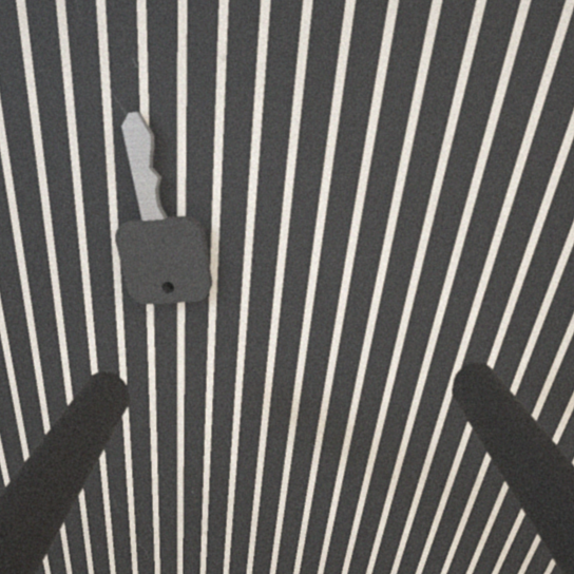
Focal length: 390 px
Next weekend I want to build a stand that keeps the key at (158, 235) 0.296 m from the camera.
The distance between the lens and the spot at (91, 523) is 0.166 m.
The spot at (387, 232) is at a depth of 0.113 m.
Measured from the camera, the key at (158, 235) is 0.114 m away.
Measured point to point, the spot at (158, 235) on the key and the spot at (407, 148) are 0.075 m apart.
